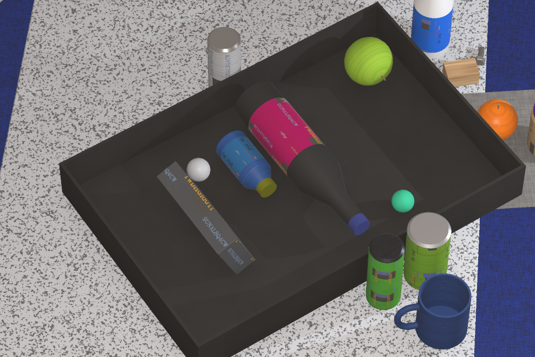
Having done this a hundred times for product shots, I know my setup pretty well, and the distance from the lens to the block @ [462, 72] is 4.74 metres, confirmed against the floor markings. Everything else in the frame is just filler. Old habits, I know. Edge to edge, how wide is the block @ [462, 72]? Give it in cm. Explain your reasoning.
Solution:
Distance = 474.0 cm (your figure)
Endpoints: (444, 75), (478, 70)
Span in pixels = sqrt((478 - 444)^2 + (75 - 70)^2) = 34 px
Focal length ≈ 2360 px
Actual span = distance * span in pixels / focal length = 474.0 * 34 / 2360 = 6.8 cm
